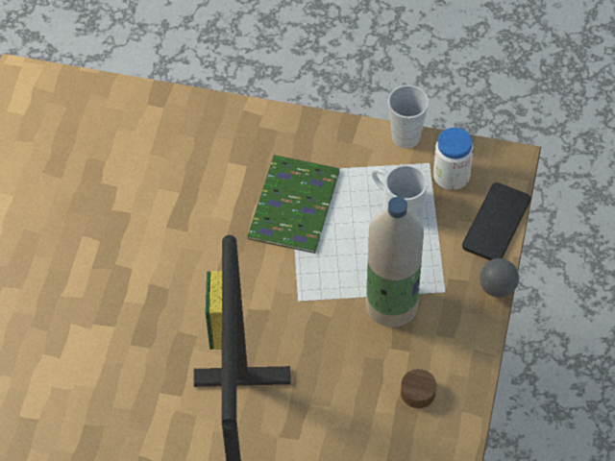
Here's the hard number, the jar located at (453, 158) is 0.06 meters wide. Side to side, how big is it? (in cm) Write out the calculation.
True size = 6.0 cm (as stated)
So the width is 6.0 cm.
